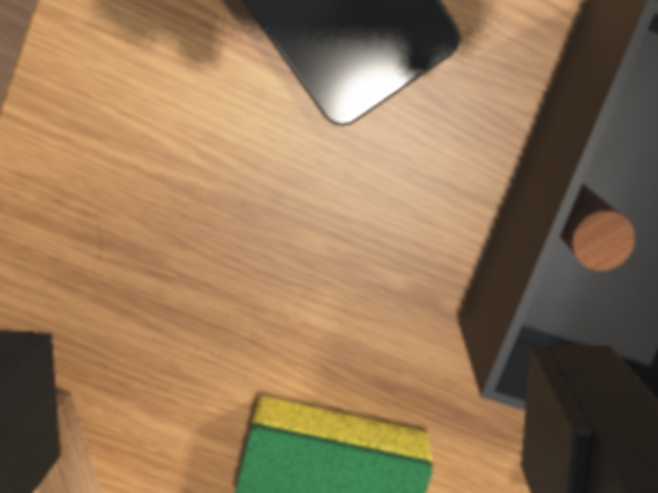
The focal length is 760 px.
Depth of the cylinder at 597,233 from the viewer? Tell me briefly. 26.3 cm.
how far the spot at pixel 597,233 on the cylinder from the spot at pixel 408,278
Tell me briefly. Approximately 10.7 cm.
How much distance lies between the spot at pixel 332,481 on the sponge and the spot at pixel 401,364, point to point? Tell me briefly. approx 6.2 cm
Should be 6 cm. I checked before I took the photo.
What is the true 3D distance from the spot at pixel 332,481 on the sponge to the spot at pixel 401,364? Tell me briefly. I get 6 cm.
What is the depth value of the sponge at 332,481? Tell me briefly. The camera is 33.9 cm from the sponge at 332,481.
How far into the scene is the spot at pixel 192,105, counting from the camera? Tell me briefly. 32 cm.
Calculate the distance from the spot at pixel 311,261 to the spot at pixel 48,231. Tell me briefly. Straight line: 11.5 cm.
